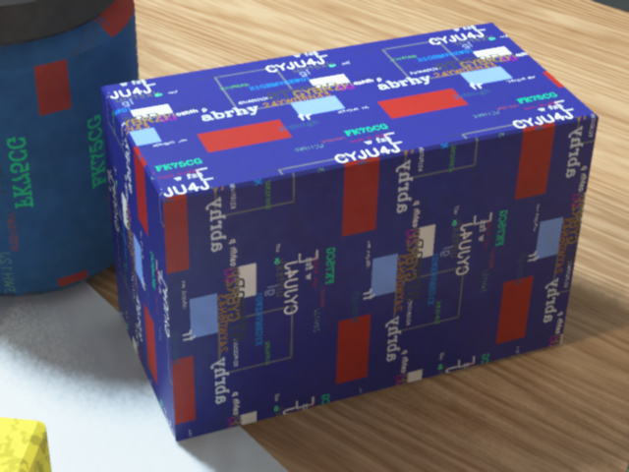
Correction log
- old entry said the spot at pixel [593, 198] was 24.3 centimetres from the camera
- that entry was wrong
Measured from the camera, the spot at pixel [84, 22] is 37.8 centimetres away.
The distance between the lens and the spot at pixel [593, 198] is 47.4 centimetres.
